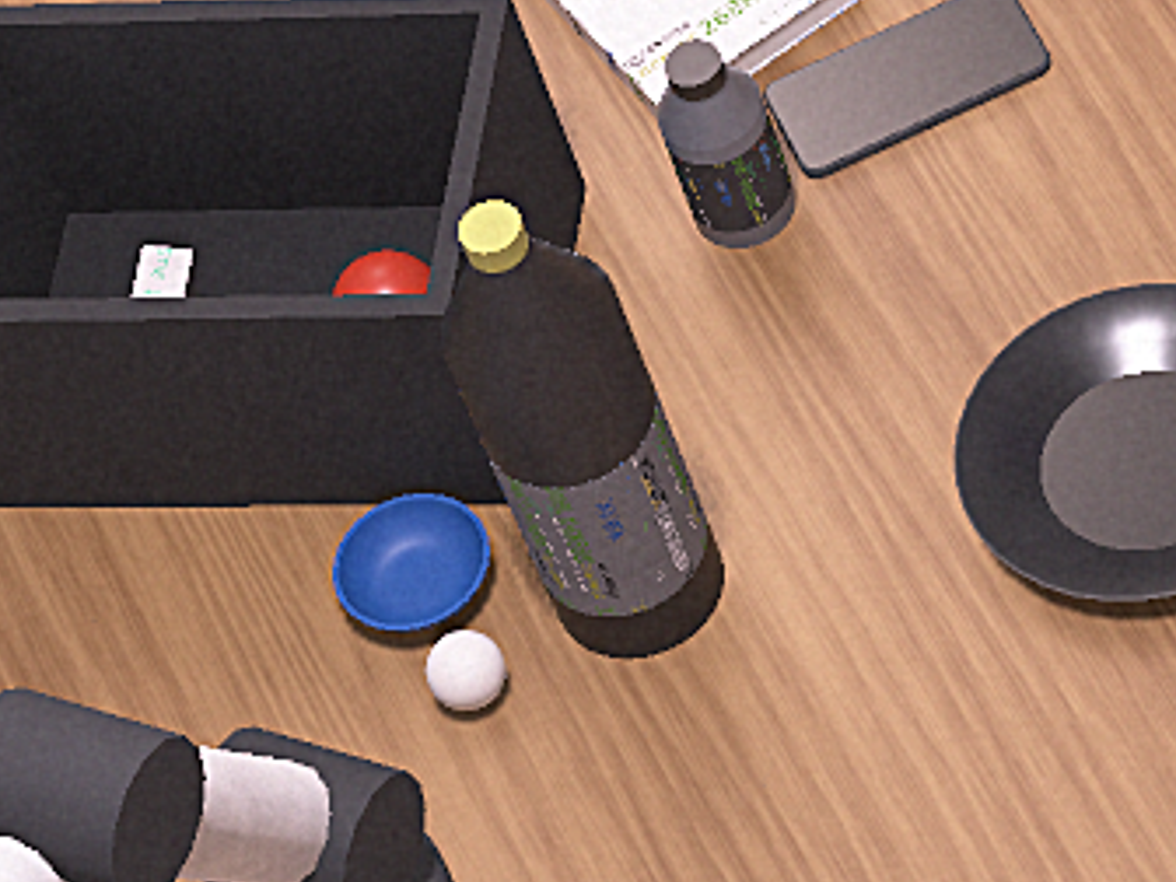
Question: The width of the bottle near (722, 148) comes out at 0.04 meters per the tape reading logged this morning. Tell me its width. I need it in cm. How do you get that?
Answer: True span ≈ 4.0 cm (as stated)
There's nothing to calculate: the width is 4.0 cm.
